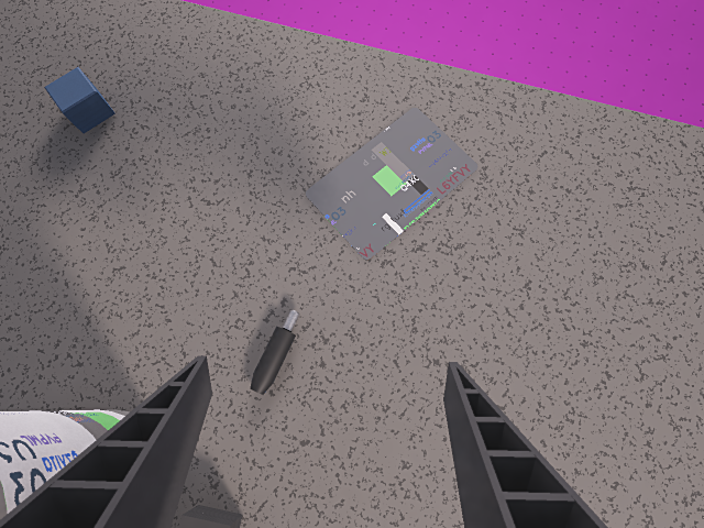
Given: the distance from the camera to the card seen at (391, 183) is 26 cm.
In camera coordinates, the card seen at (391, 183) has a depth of 26 cm.
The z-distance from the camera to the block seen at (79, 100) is 25.6 cm.
